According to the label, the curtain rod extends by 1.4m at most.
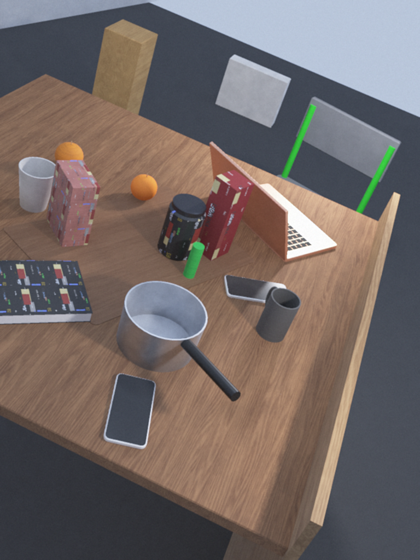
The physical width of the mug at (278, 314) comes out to 0.07m.
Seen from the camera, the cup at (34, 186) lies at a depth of 1.55m.
